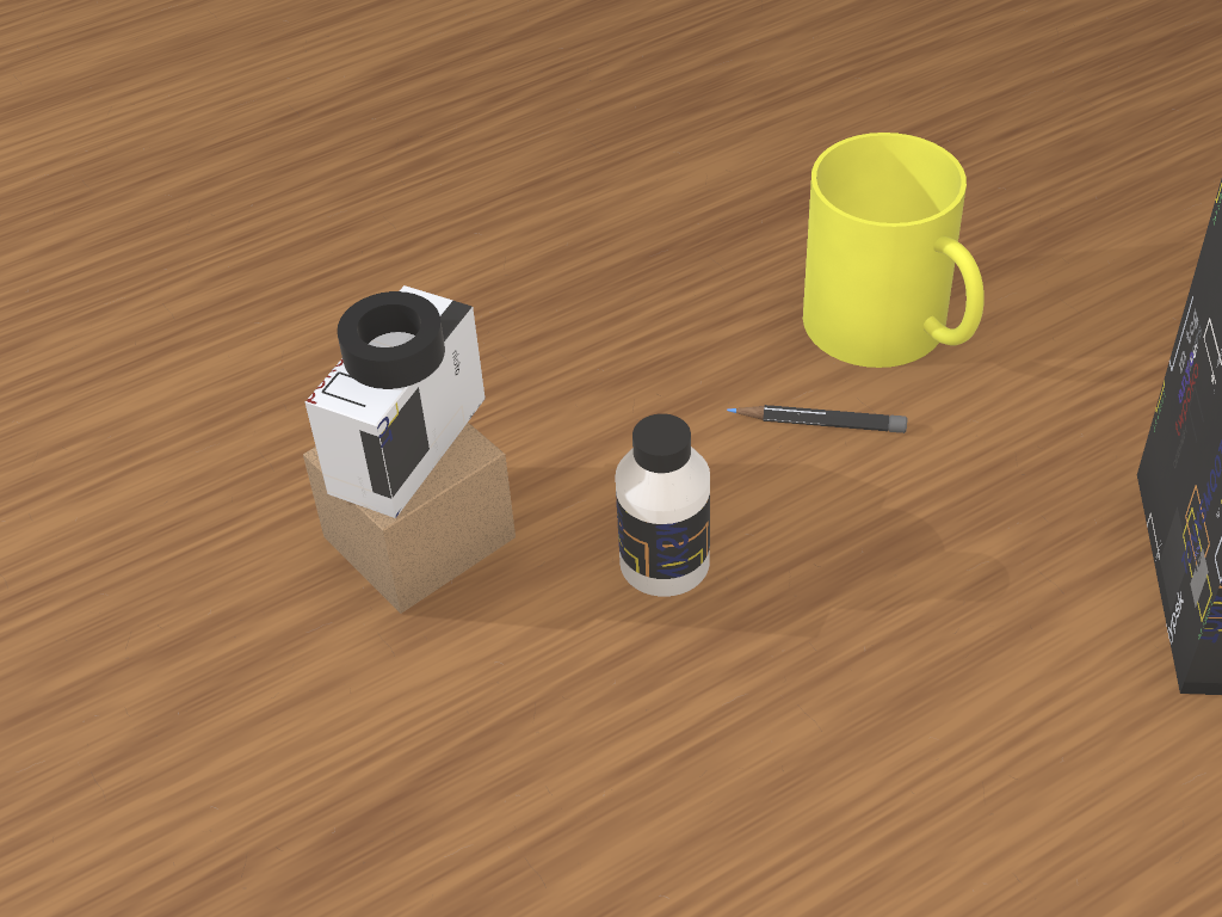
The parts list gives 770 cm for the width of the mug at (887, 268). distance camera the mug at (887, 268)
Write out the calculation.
770 cm can't be right, so I'll go by the picture.
Physical size ≈ 9.7 cm
Opposite edges: (807, 250), (967, 250)
Apparent size = 967 − 807 = 160 px
Focal length ≈ 1640 px
Distance = focal length × physical size ÷ apparent size = 1640 × 9.7 ÷ 160 = 99.4 cm
